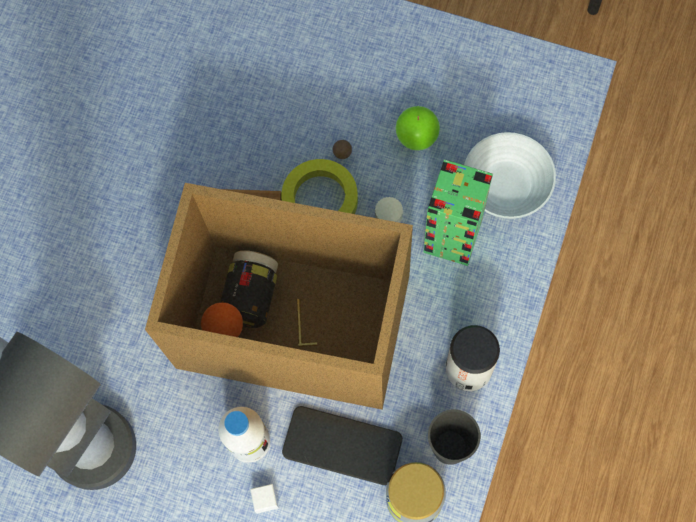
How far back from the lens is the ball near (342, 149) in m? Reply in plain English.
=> The z-distance from the camera to the ball near (342, 149) is 1.7m.
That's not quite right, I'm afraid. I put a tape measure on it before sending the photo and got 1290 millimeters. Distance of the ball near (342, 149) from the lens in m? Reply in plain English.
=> The ball near (342, 149) sits 1.29m from the camera.
